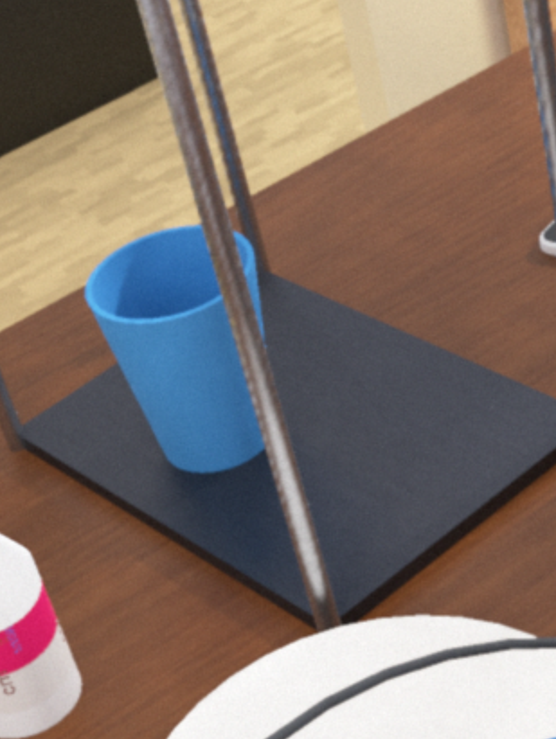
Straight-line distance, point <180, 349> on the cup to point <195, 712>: 179mm.
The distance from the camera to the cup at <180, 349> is 860mm.
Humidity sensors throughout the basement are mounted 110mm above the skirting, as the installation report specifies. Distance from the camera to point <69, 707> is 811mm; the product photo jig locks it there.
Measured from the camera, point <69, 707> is 811mm away.
